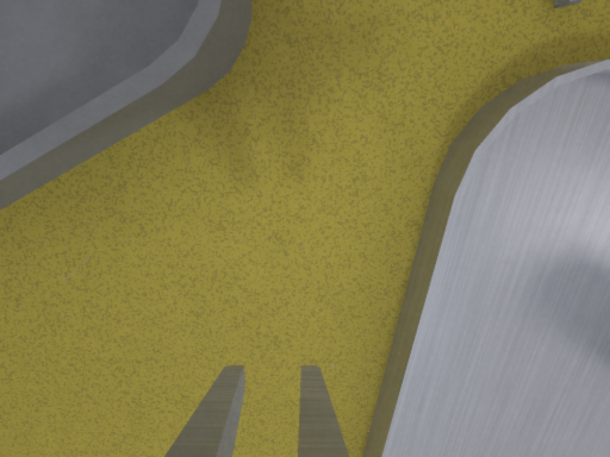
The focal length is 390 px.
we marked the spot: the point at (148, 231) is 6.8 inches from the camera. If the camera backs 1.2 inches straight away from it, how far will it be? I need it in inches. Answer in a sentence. That comes to 8 inches.
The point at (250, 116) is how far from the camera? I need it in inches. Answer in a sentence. Along the camera's viewing axis, the point at (250, 116) is 6.2 inches out.
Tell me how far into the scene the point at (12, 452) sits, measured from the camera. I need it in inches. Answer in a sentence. Seen from the camera, the point at (12, 452) lies at a depth of 8.2 inches.
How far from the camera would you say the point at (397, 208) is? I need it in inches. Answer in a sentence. In camera coordinates, the point at (397, 208) has a depth of 6.8 inches.
